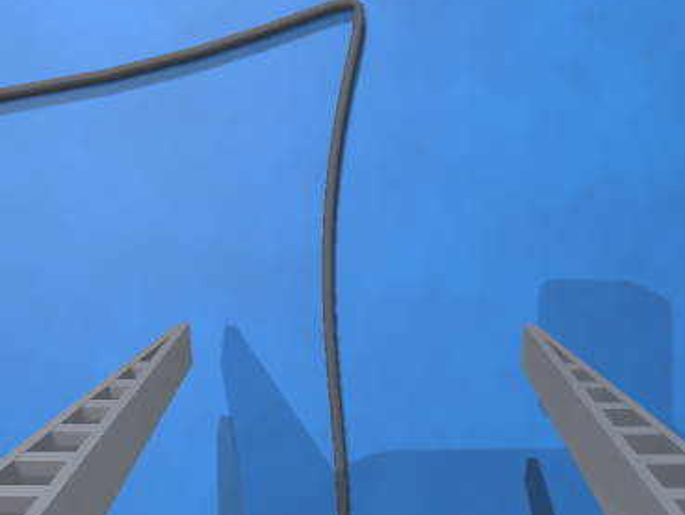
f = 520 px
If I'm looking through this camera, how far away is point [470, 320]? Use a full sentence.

In camera coordinates, point [470, 320] has a depth of 19 cm.

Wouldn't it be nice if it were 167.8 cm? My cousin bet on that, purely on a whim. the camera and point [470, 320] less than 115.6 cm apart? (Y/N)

Y.

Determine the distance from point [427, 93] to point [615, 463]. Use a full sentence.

From point [427, 93] to point [615, 463] it is 13.4 cm.

